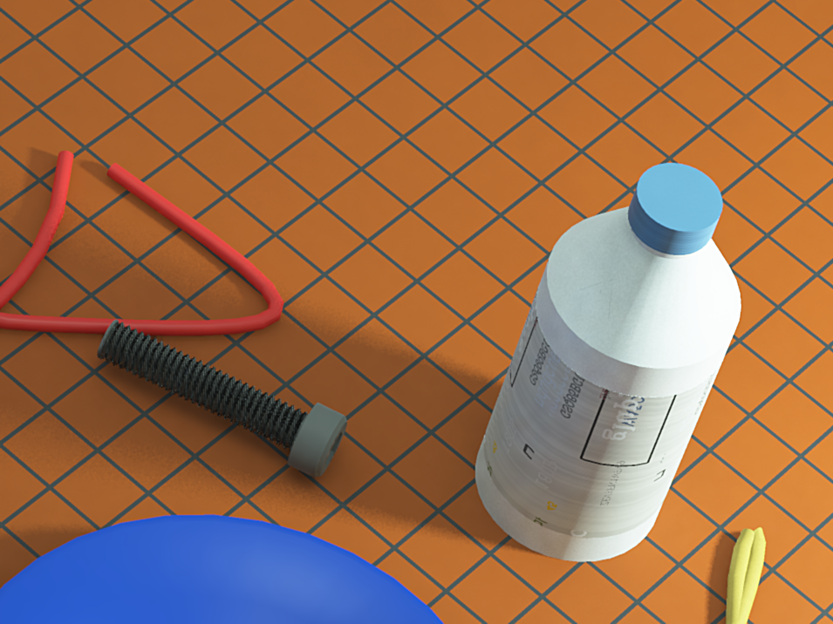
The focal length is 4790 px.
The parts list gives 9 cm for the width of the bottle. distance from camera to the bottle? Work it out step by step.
Actual size ≈ 9.0 cm (as stated)
Opposite edges: (525, 323), (707, 396)
Apparent size = sqrt((707 - 525)^2 + (396 - 323)^2) = 196 px
Depth = focal length * actual size / apparent size = 4790 * 9.0 / 196 = 219.9 cm
